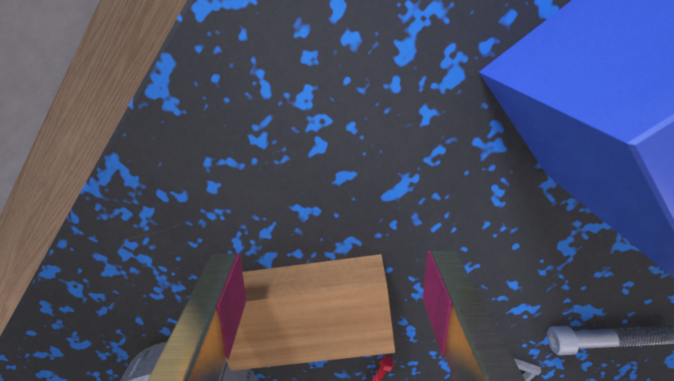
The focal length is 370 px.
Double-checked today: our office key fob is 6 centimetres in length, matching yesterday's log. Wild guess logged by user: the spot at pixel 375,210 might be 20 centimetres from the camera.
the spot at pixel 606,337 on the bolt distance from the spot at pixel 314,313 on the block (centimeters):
13.4
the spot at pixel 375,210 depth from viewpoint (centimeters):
14.9
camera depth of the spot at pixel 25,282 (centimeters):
93.2
